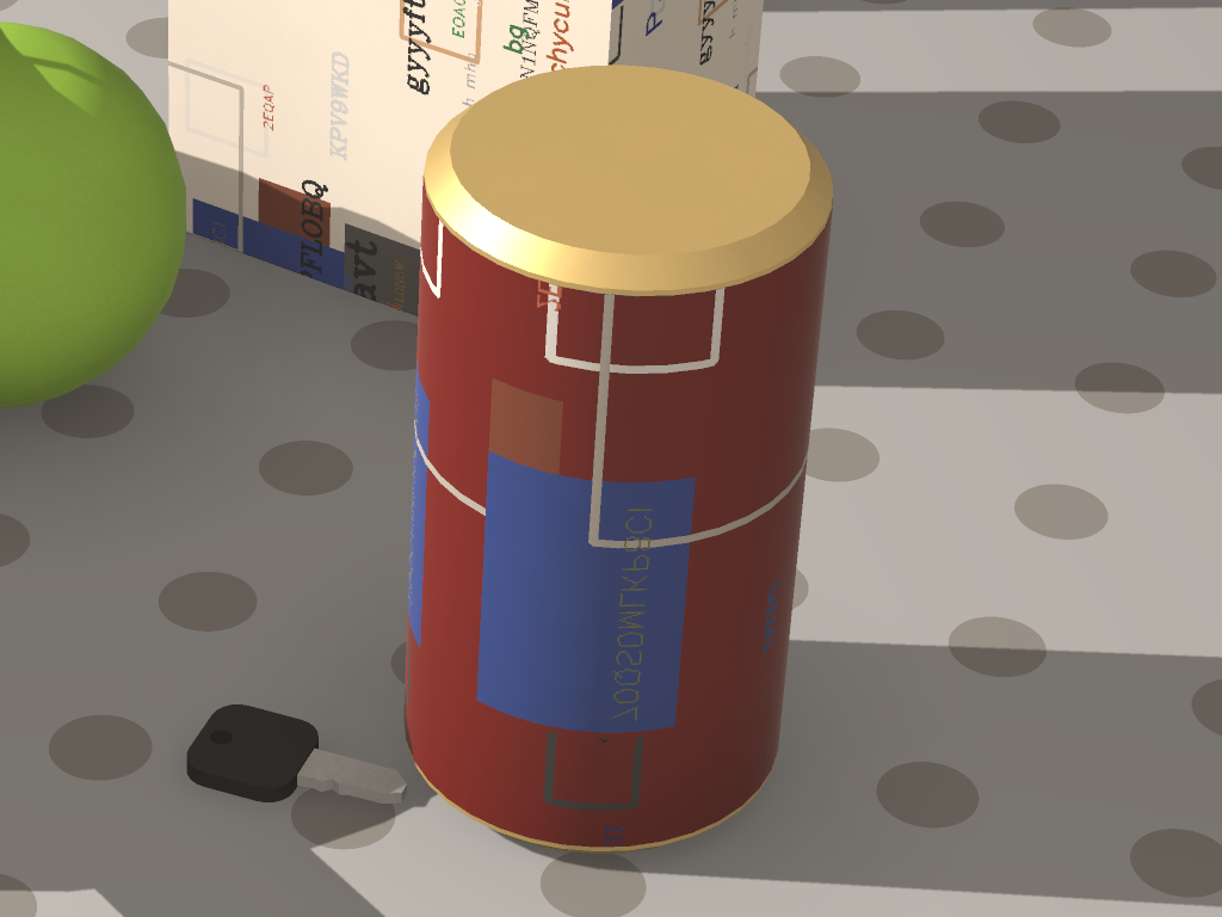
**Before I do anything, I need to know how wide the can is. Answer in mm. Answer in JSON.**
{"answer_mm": 65}

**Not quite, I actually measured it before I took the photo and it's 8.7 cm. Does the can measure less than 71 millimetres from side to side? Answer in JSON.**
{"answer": false}

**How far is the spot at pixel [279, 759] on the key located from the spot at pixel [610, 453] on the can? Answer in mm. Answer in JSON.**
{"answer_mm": 136}

